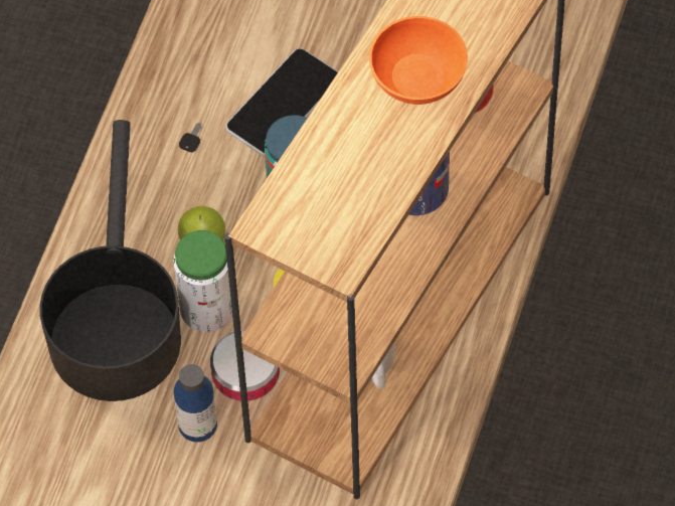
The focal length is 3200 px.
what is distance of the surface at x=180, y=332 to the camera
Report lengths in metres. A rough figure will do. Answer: 4 m
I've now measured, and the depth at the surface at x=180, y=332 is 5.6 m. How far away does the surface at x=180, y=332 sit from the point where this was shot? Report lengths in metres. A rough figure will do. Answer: 5.6 m
